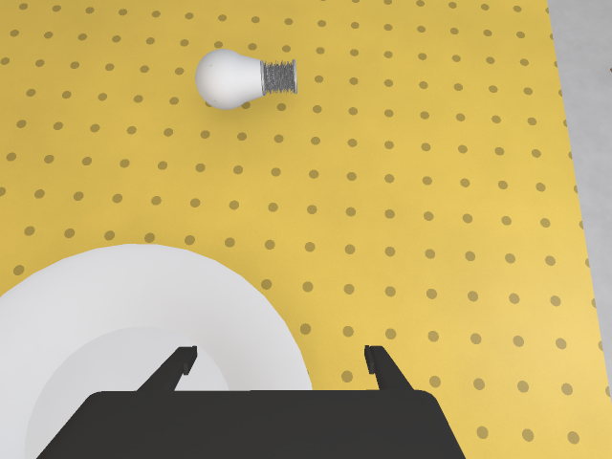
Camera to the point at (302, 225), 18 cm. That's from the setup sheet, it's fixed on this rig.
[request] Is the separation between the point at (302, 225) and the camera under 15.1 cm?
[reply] no
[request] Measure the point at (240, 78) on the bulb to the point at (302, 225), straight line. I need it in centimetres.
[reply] Straight line: 6.7 cm.
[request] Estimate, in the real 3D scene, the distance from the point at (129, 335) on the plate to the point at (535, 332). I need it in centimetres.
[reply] I get 15.9 cm.
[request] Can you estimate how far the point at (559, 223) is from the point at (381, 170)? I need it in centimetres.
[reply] Straight line: 8 cm.
